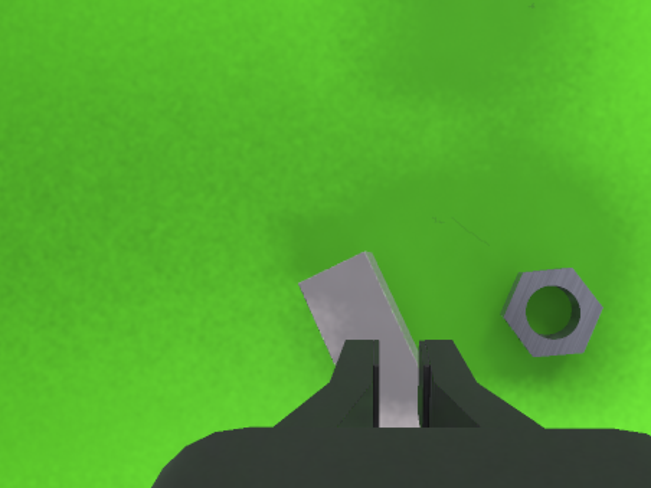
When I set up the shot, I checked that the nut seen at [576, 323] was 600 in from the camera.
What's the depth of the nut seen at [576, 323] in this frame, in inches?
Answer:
I think there's been a mix-up: it looks like 7 in, not 600 in.
